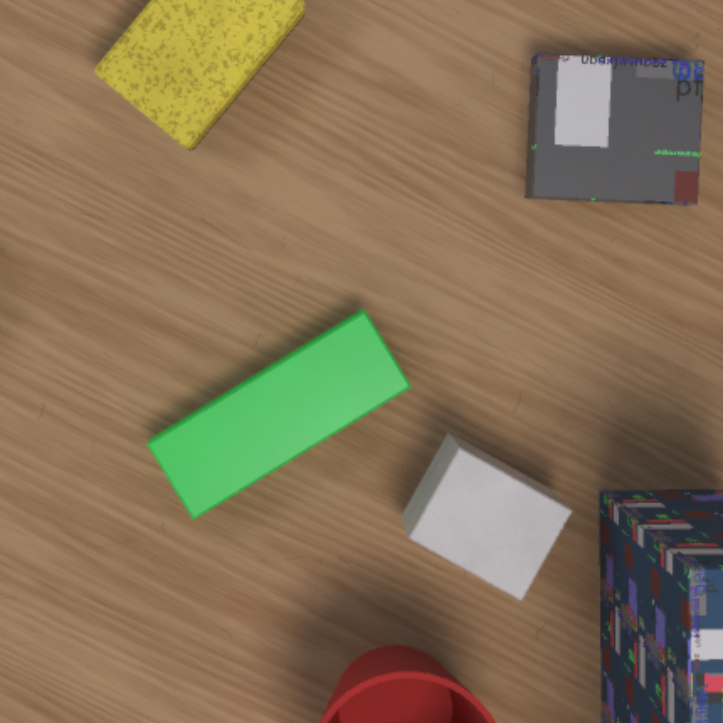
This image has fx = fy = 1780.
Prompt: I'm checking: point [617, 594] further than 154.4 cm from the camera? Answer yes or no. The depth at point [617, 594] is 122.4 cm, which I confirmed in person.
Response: no

